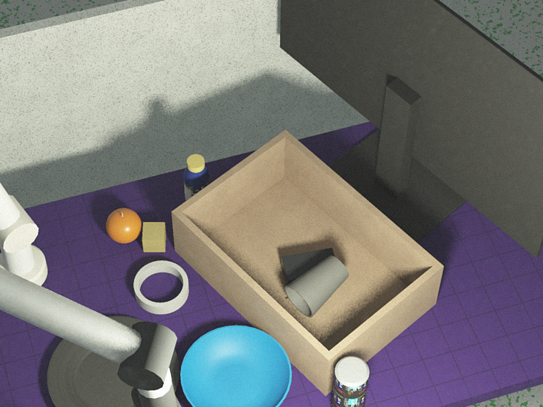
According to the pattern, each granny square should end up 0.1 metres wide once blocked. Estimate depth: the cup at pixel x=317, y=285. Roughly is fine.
Approximately 2.3 metres.

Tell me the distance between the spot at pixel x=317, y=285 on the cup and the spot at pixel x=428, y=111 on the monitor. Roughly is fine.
Approximately 0.3 metres.

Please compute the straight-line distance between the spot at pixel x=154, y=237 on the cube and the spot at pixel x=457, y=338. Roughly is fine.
Approximately 0.5 metres.

